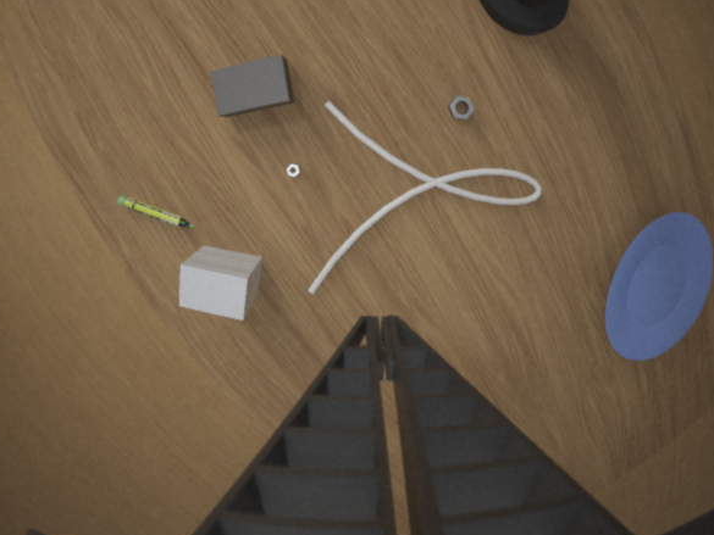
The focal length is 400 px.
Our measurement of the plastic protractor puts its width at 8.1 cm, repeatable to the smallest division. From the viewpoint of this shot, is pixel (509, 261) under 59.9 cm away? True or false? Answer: true
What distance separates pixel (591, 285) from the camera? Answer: about 38.5 cm
